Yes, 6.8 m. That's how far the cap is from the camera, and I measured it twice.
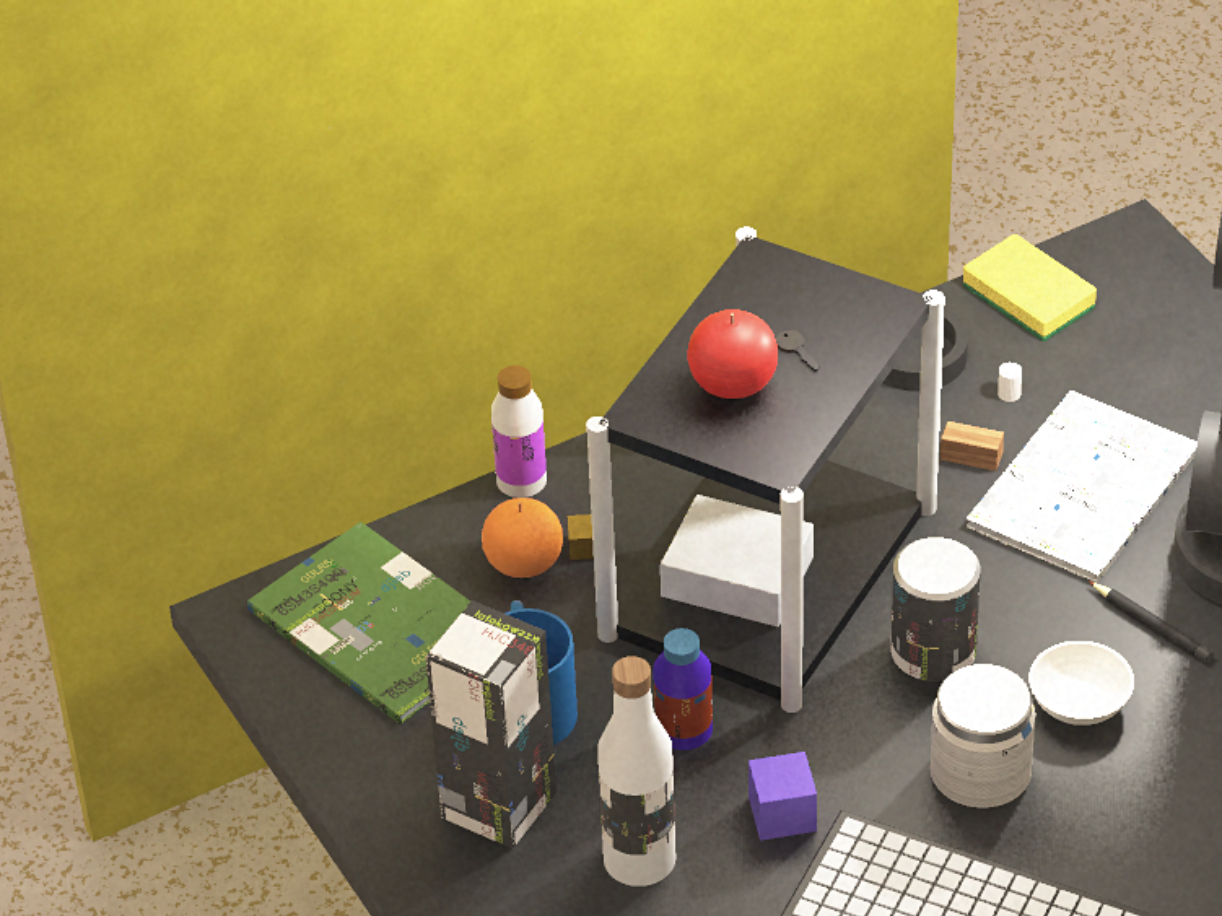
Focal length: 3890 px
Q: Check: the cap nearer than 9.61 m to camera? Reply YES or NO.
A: YES.
